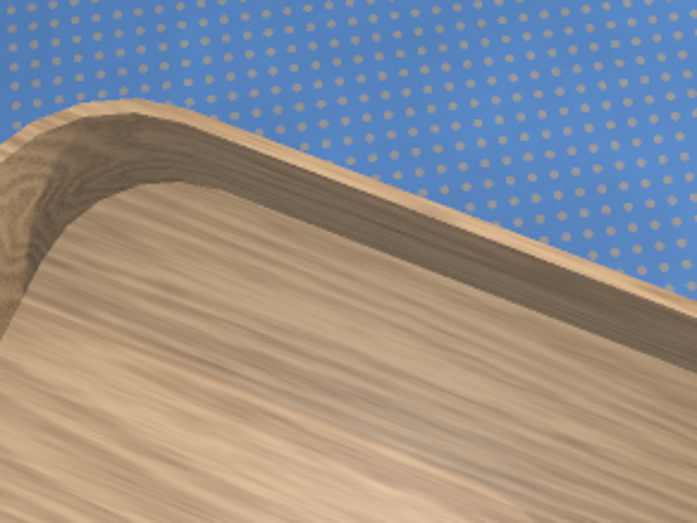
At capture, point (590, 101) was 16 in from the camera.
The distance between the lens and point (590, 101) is 16 in.
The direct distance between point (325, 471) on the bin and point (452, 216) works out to 5 in.
